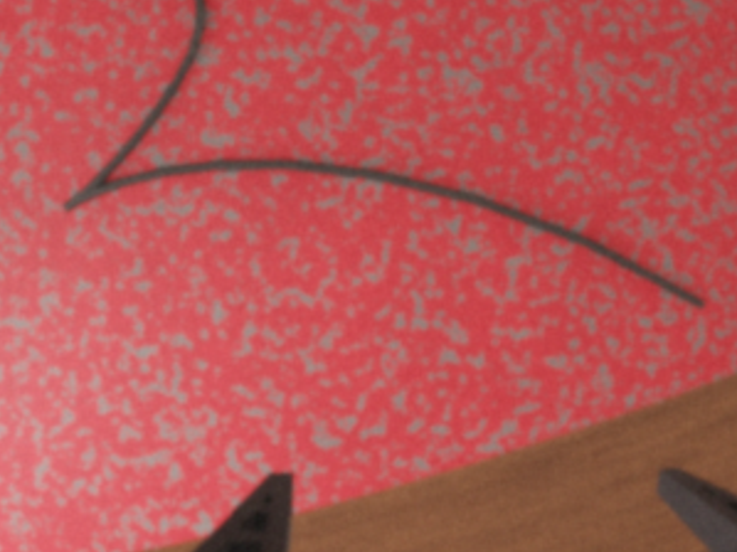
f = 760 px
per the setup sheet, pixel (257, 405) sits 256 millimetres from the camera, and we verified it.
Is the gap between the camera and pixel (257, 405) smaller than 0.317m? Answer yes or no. Yes
